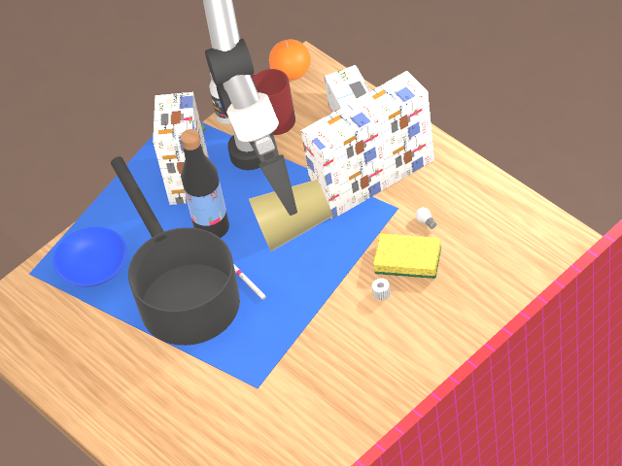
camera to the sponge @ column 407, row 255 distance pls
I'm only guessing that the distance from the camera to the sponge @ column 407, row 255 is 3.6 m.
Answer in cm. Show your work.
True size ≈ 10.3 cm
Edges: (375, 253), (438, 258)
Size in the image = √((438 − 375)² + (258 − 253)²) = 63 px
Focal length ≈ 1940 px
Depth = focal length × true size ÷ size in the image = 1940 × 10.3 ÷ 63 = 317.2 cm
